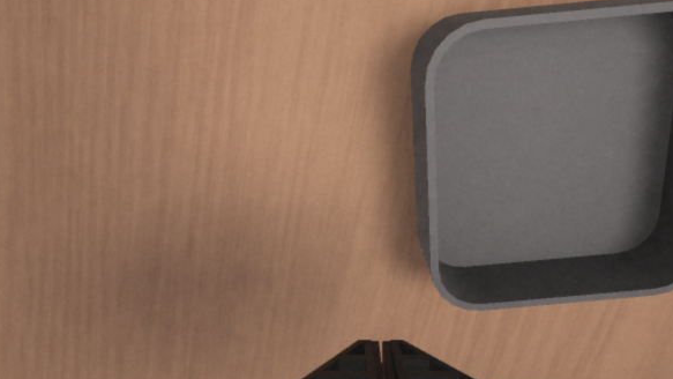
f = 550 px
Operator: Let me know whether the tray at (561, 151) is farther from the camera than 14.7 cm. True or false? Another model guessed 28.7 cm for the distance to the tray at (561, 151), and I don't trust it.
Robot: True.
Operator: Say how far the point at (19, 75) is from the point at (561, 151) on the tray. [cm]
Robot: ~20.1 cm
